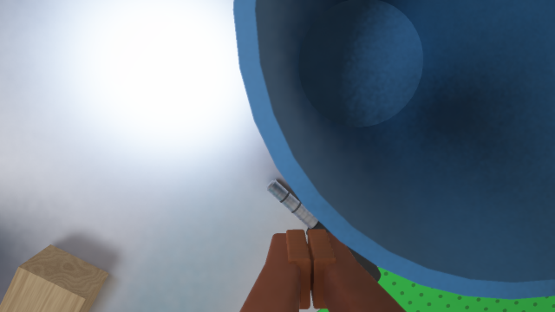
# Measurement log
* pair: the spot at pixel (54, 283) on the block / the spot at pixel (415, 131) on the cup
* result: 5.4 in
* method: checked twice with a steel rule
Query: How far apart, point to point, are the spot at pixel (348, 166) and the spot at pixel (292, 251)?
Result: Measured in 3D, the distance from the spot at pixel (348, 166) to the spot at pixel (292, 251) is 1 in.
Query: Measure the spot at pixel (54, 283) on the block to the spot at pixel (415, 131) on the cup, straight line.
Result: Measured in 3D, the distance from the spot at pixel (54, 283) on the block to the spot at pixel (415, 131) on the cup is 5.4 in.
